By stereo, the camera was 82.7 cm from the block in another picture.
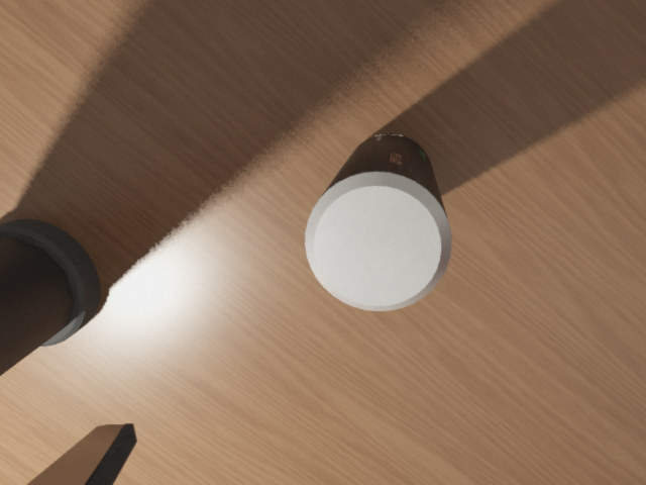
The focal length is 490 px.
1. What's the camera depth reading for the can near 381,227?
16.9 cm
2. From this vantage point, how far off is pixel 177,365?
36.7 cm
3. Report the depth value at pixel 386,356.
33.7 cm
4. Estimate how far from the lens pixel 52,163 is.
33 cm
